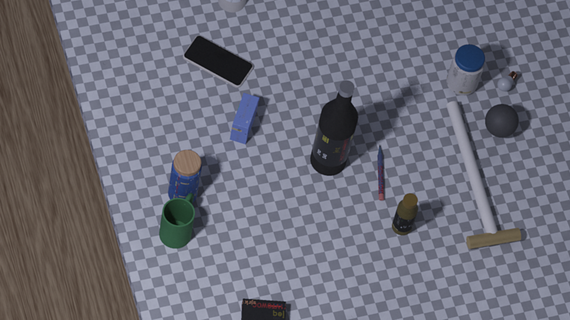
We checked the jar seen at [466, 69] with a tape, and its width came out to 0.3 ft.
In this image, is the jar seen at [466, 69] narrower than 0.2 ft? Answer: No
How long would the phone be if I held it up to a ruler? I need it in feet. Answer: 0.6 ft
